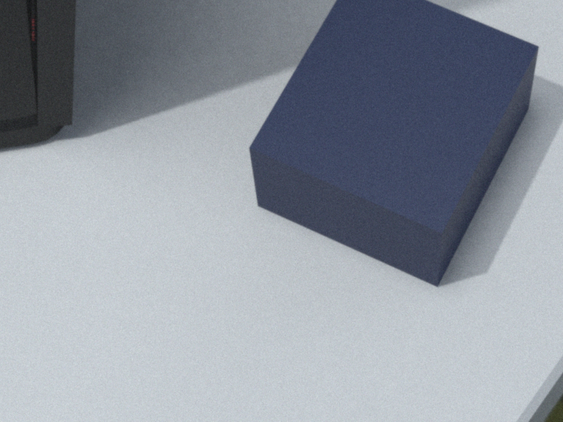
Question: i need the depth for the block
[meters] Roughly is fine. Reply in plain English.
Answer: The scene depth at the block is 0.37 m.

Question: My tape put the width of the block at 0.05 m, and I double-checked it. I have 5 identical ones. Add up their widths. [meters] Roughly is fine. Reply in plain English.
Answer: That comes to 0.25 m.

